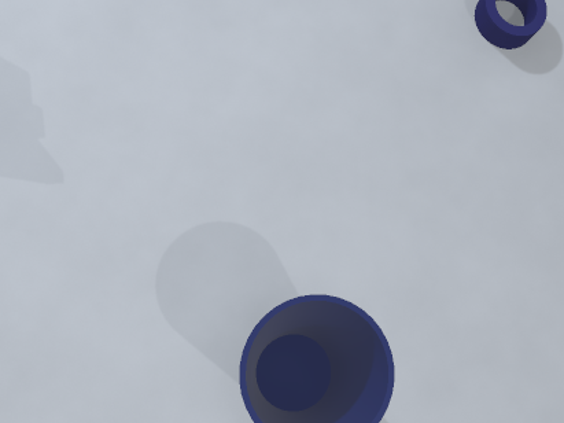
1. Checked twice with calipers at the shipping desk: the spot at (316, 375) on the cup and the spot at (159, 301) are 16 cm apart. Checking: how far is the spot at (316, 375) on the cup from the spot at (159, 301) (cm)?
16 cm
